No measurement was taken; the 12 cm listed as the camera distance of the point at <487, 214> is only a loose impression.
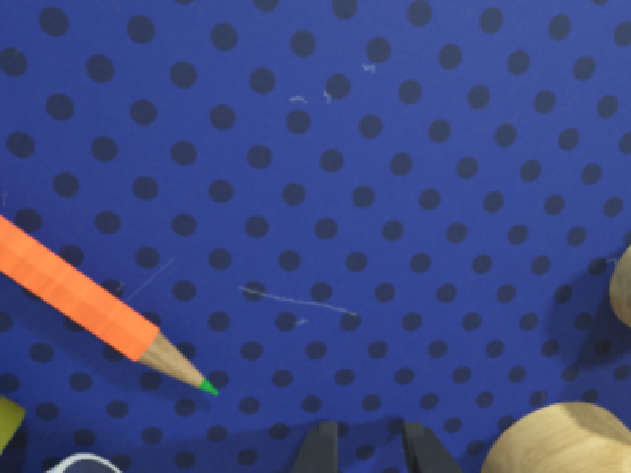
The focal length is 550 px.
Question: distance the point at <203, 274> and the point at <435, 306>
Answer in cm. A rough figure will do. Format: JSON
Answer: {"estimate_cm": 6}

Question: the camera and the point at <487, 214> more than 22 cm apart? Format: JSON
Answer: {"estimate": false}

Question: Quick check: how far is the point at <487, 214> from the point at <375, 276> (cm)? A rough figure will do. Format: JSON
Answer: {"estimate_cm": 3}

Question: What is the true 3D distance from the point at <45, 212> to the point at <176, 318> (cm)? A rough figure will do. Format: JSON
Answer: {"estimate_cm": 4}

